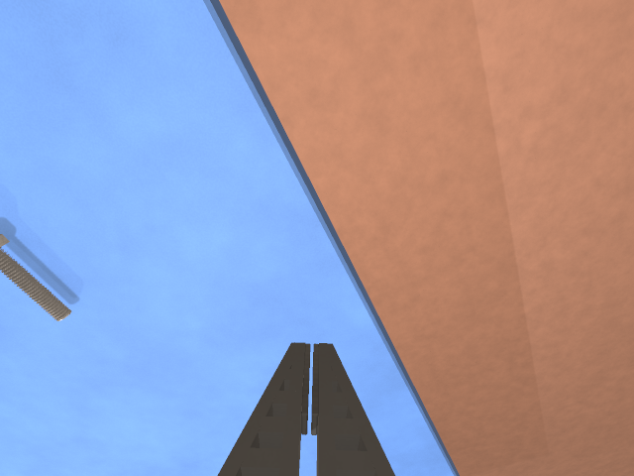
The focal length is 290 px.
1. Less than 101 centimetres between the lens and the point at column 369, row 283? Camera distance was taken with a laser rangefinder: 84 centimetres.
Yes.
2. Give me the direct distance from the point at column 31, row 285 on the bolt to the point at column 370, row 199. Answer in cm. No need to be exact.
Around 66 centimetres.
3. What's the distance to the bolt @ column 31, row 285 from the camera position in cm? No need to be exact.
Around 11 centimetres.
